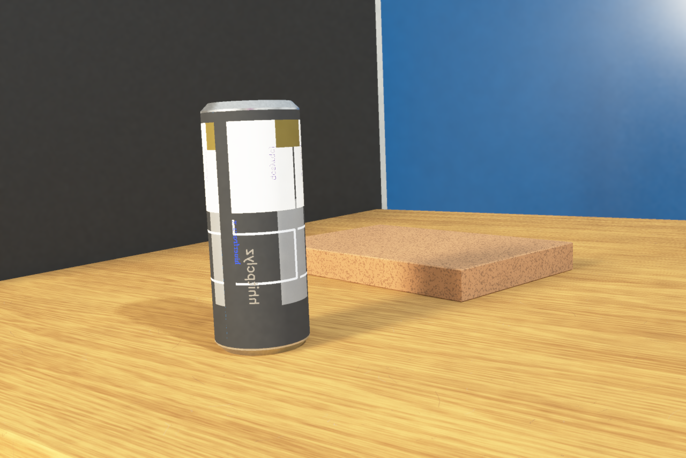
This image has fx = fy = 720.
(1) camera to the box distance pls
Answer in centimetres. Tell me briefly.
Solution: Measured from the camera, the box is 52 centimetres away.
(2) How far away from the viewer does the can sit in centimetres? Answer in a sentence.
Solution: The can has a depth from the camera of 37.3 centimetres.
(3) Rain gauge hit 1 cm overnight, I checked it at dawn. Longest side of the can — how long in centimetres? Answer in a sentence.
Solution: The overall length of the can works out to 13.3 centimetres.
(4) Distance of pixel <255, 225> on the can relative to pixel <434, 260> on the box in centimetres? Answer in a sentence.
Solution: Taking depth into account, pixel <434, 260> on the box and pixel <255, 225> on the can are 18.6 centimetres apart.
